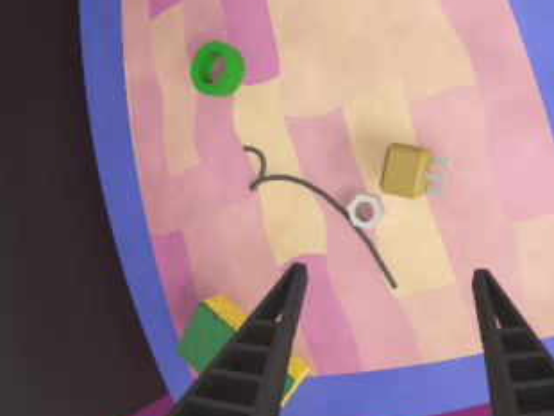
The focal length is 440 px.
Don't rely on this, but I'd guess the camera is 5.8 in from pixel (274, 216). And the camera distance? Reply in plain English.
The camera is separated from pixel (274, 216) by 15.6 in.
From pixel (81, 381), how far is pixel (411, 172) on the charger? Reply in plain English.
The 3D distance between pixel (411, 172) on the charger and pixel (81, 381) comes to 22.9 in.
